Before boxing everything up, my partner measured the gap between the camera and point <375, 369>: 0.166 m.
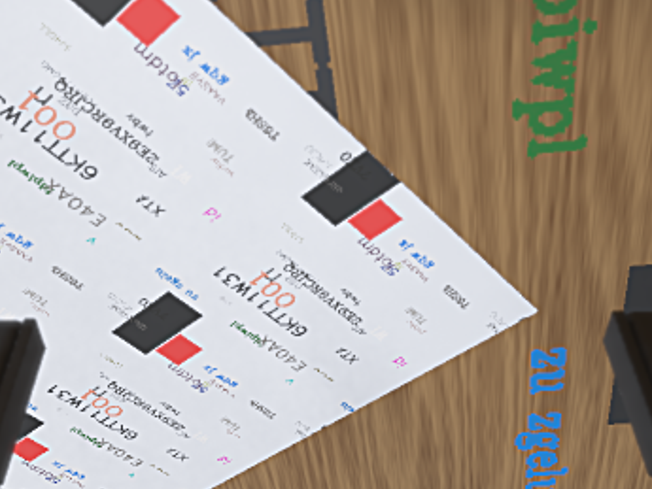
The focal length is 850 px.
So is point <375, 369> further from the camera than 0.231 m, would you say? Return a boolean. false
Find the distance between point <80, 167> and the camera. 0.135 m
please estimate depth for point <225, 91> 0.125 m
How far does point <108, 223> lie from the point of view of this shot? 0.143 m
